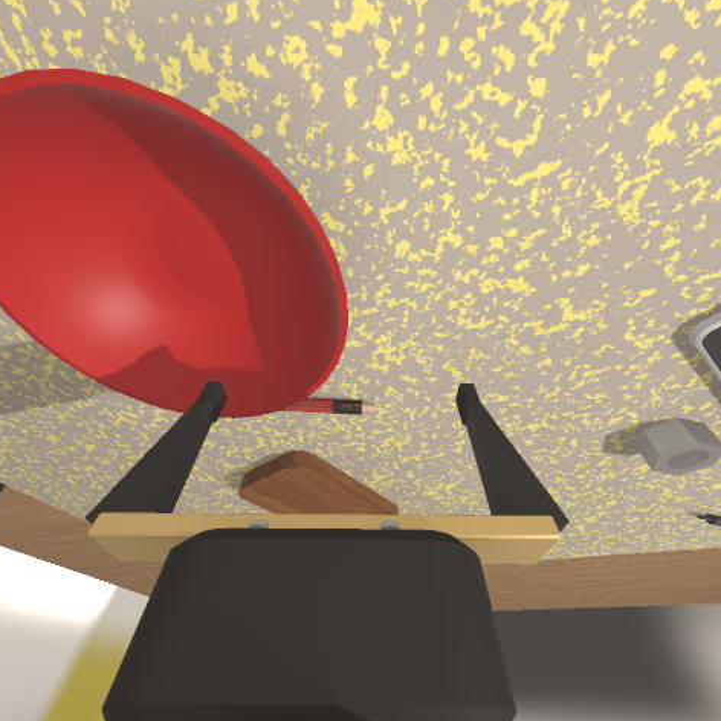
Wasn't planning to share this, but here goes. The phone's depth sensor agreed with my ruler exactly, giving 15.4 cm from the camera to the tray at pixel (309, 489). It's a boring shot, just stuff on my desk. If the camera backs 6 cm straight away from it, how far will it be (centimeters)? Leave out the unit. 21.4
